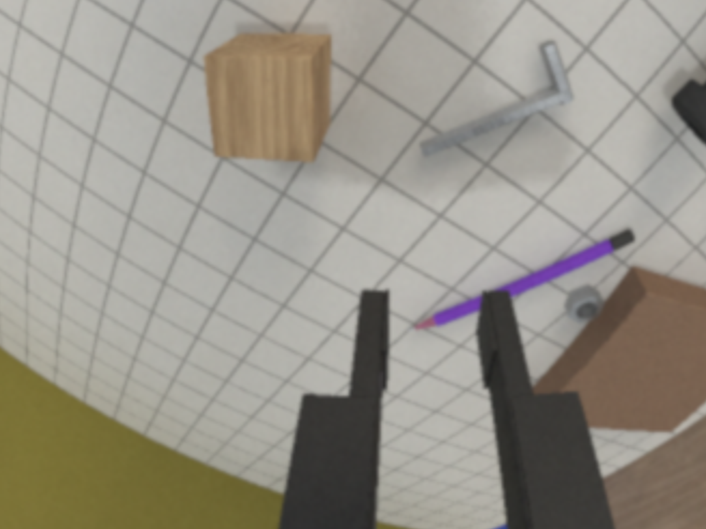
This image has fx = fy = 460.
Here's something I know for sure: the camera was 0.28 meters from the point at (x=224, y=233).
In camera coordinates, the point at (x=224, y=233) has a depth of 0.28 meters.
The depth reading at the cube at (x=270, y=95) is 0.17 meters.
